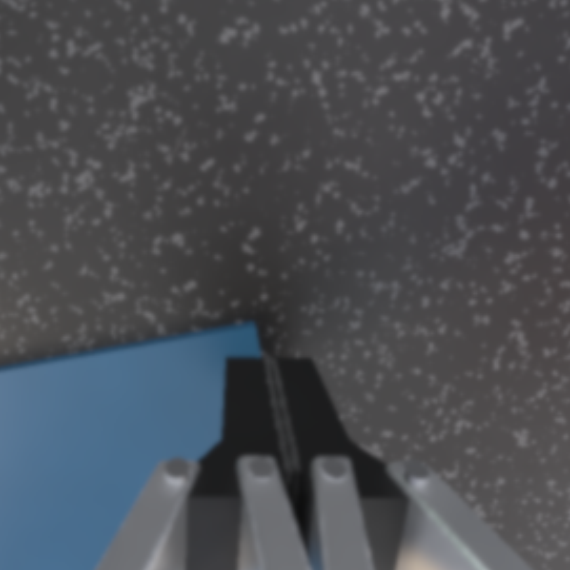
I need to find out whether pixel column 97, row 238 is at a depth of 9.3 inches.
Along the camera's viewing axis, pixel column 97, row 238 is 4.8 inches out.
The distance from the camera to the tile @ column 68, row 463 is 5.9 inches.
